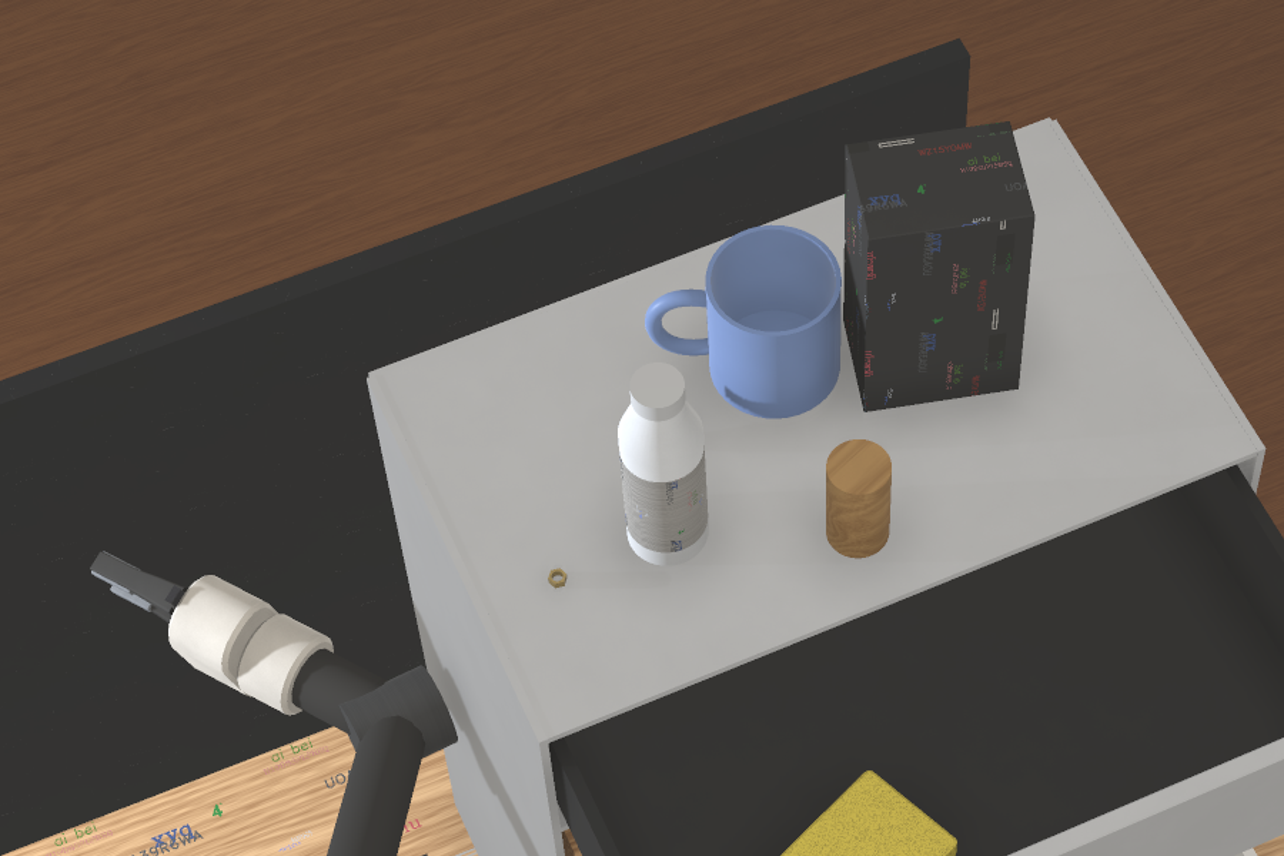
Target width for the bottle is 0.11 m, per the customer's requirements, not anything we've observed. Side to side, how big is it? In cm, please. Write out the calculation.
Distance ≈ 182.5 cm
Edges: (620, 467), (704, 460)
Size in the image = √((704 - 620)² + (467 - 460)²) = 84 px
Focal length ≈ 3290 px
Real size = distance × size in the image / focal length = 182.5 × 84 / 3290 = 4.7 cm
